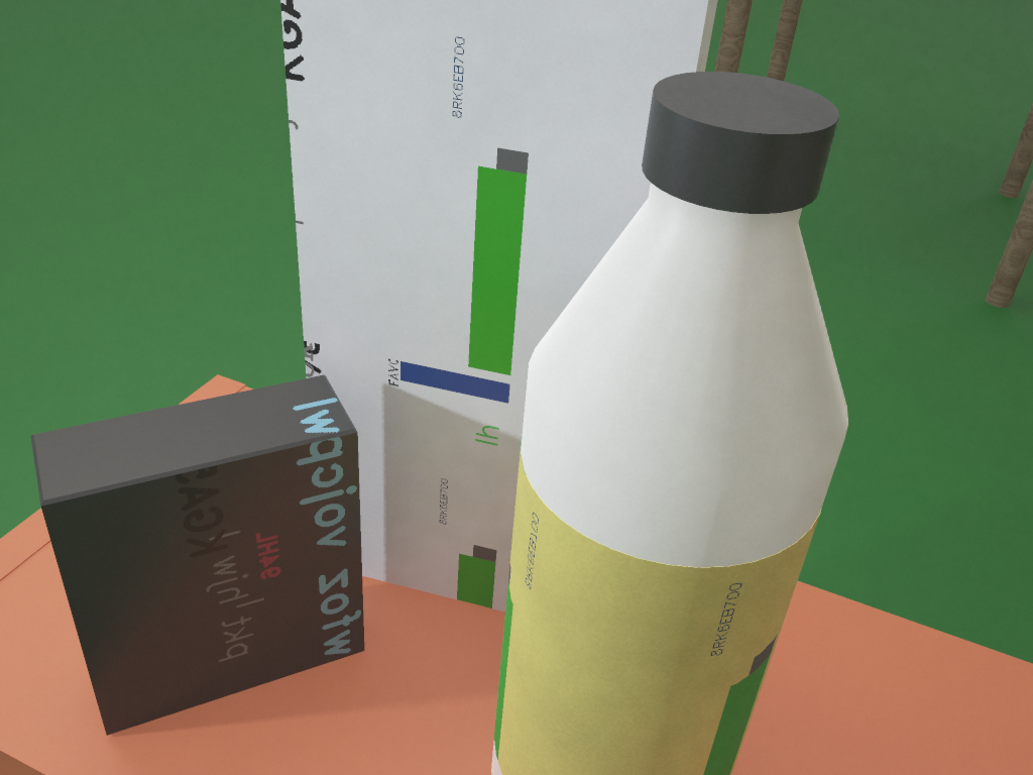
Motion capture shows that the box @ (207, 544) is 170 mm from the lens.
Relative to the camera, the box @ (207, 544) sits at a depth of 170 mm.
